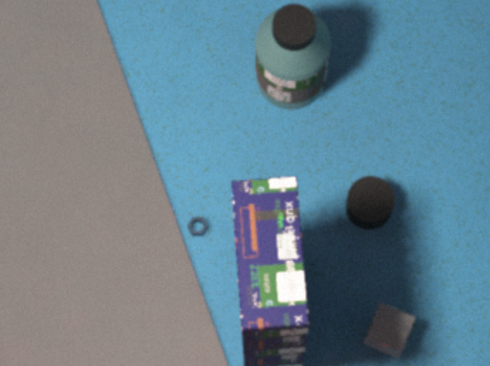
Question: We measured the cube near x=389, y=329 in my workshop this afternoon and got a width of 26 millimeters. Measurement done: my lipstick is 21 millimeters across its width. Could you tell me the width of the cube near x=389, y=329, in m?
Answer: 0.026 meters.

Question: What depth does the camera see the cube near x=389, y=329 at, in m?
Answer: About 1.111 meters.

